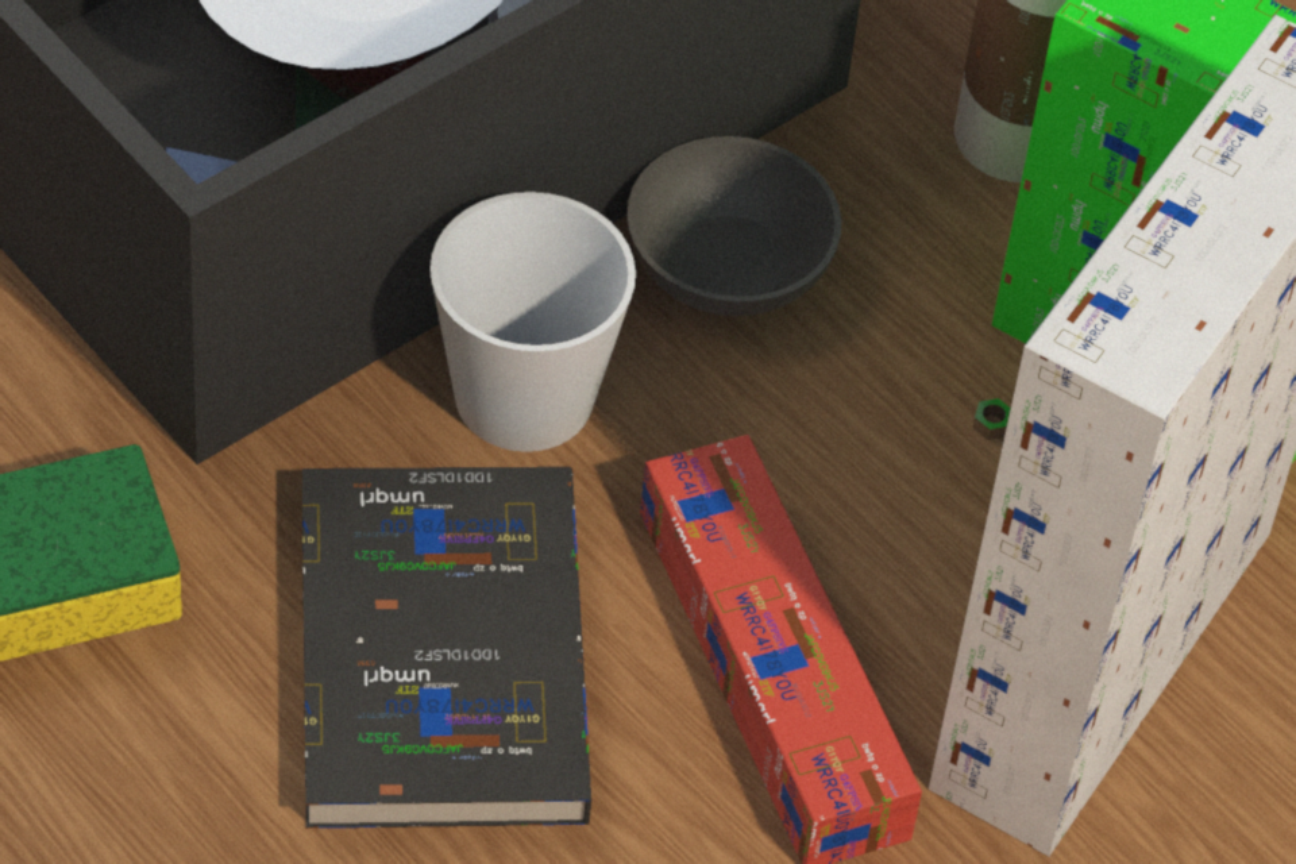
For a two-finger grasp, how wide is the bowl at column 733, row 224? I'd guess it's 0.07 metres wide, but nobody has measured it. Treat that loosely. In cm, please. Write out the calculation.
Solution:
Distance ≈ 199.3 cm
Endpoints: (629, 226), (840, 226)
Apparent size = 840 - 629 = 211 px
Focal length ≈ 4360 px
Real size = distance · apparent size / focal length = 199.3 · 211 / 4360 = 9.6 cm
